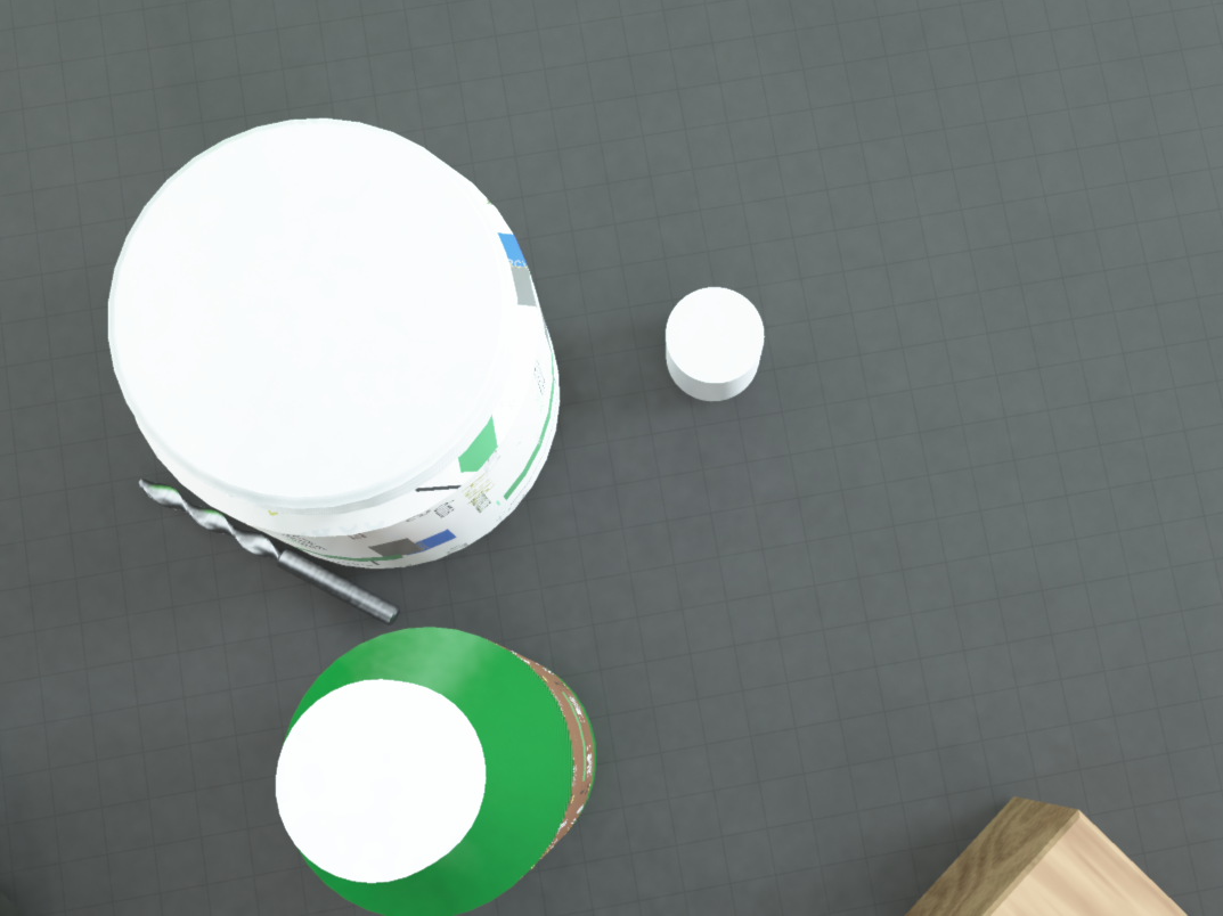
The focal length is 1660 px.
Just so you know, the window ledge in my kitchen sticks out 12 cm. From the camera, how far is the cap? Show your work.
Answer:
Physical size: about 2.4 cm
Edge pixels: (666, 344), (761, 344)
Apparent size = 761 - 666 = 95 px
Distance = focal length * physical size / apparent size = 1660 * 2.4 / 95 = 41.9 cm
